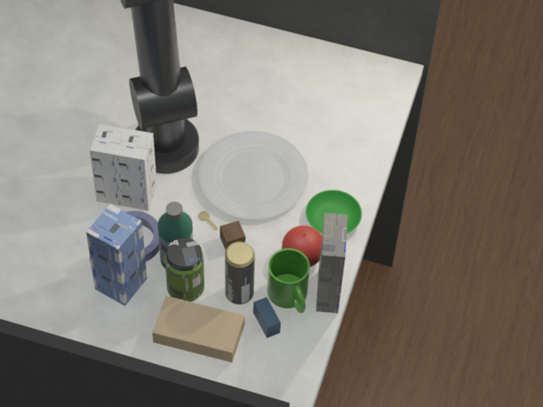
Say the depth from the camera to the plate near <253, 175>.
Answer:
Its depth is about 2.64 meters.
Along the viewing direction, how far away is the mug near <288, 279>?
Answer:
2.5 meters.
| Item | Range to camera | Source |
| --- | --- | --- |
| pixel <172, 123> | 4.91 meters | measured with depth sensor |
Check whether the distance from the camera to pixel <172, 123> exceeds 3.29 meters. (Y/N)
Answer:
Y.
